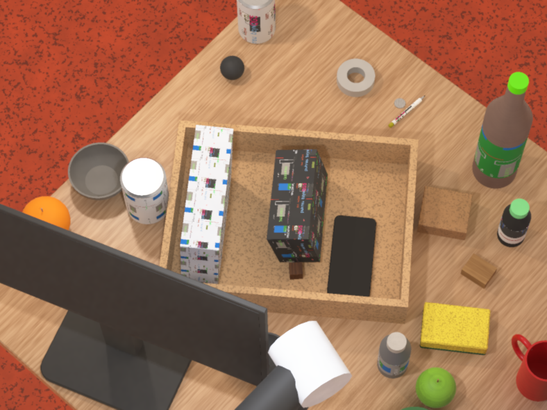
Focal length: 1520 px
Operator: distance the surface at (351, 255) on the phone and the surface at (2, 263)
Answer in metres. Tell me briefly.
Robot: I'd say 0.59 m.
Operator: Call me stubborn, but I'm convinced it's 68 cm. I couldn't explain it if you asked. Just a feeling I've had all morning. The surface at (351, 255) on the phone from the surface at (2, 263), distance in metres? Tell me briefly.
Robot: About 0.59 m apart.
